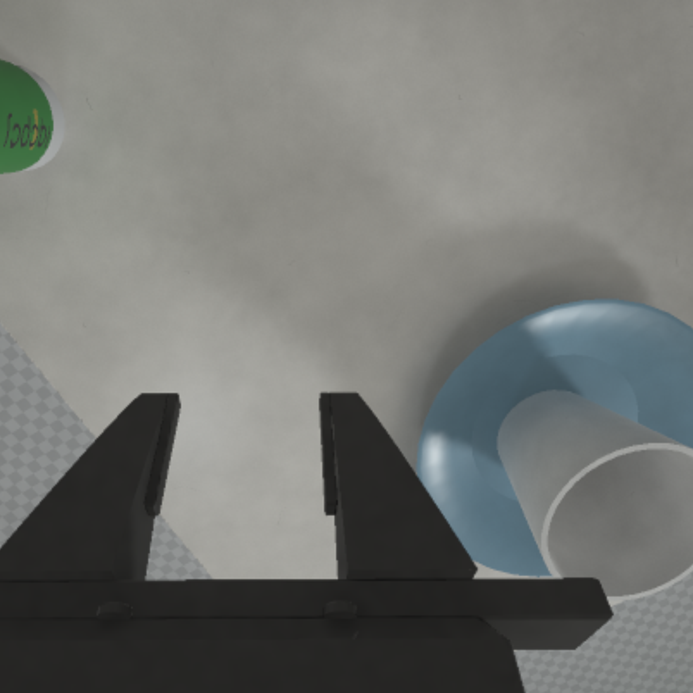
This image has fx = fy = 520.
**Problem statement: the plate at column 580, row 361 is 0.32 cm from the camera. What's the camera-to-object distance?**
0.32 cm can't be right. It looks like about 0.321 metres.

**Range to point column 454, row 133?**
Approximately 0.264 metres.

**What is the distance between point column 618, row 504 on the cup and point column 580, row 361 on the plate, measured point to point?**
Approximately 0.082 metres.

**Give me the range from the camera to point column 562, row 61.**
Approximately 0.259 metres.

